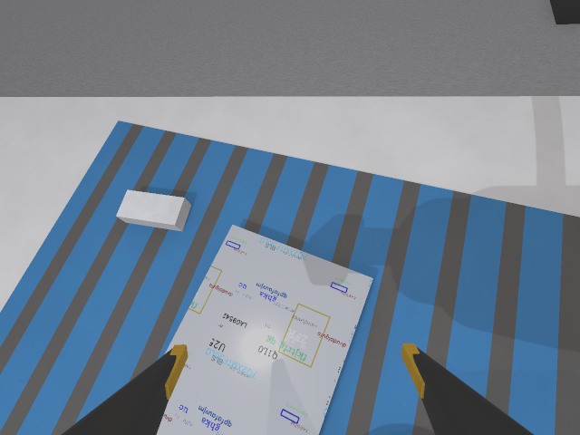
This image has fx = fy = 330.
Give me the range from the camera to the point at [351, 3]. Around 167.2 centimeters
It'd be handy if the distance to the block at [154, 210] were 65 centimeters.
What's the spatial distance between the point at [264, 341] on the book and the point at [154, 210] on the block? Around 15.5 centimeters
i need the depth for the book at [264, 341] Around 24.9 centimeters
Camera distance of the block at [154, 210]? Around 30.6 centimeters
